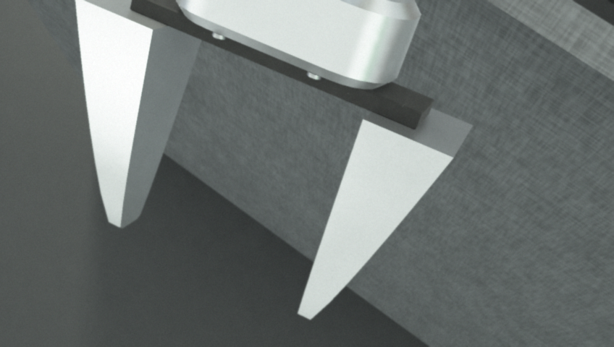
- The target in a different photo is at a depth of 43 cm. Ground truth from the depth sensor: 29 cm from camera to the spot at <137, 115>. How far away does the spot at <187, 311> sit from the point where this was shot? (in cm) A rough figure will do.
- 114 cm from the camera.
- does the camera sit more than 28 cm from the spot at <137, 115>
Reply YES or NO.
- YES.
